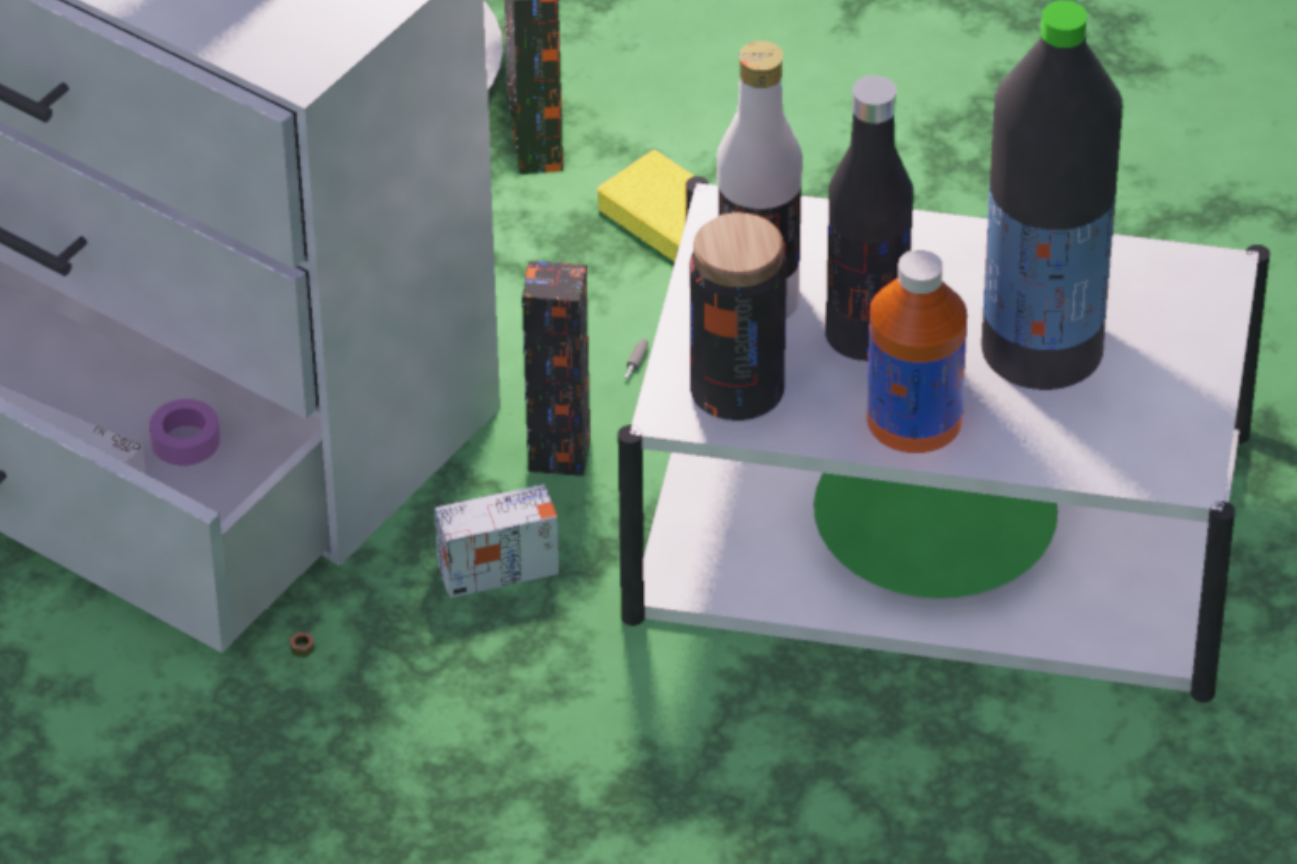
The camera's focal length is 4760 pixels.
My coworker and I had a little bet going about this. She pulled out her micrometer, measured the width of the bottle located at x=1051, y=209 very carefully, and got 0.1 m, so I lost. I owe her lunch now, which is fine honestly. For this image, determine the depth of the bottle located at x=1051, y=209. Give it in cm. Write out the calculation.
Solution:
Physical size = 10.0 cm (from the question)
Edge pixels: (988, 191), (1115, 198)
Size in pixels = sqrt((1115 - 988)**2 + (198 - 191)**2) = 127 px
Depth = focal length * physical size / size in pixels = 4760 * 10.0 / 127 = 374.8 cm
